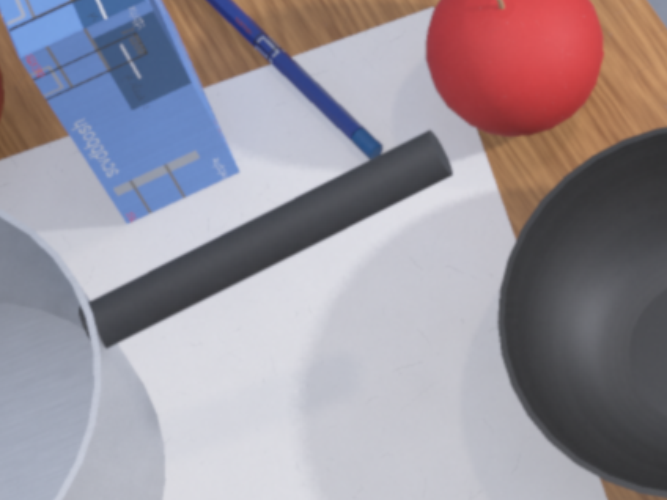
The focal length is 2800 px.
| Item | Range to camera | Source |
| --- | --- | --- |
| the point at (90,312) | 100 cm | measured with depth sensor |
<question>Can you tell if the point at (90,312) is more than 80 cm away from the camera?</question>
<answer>yes</answer>
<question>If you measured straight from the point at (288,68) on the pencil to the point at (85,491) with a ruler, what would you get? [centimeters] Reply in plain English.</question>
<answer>I get 22 cm.</answer>
